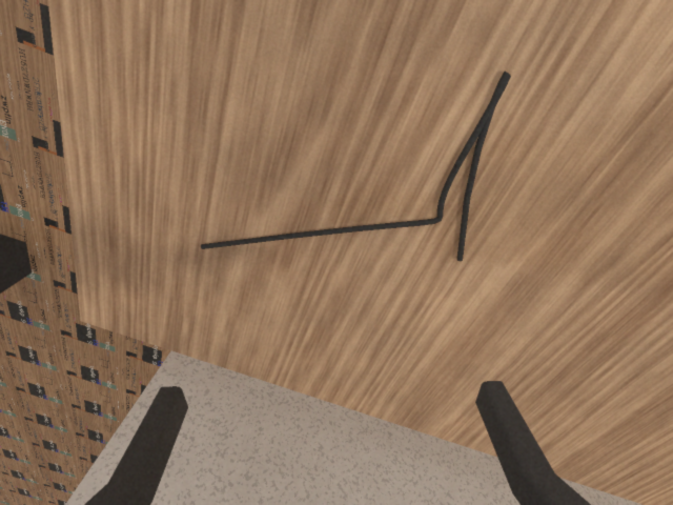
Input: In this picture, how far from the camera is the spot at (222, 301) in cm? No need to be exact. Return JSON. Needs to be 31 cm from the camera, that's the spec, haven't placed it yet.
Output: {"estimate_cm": 27}
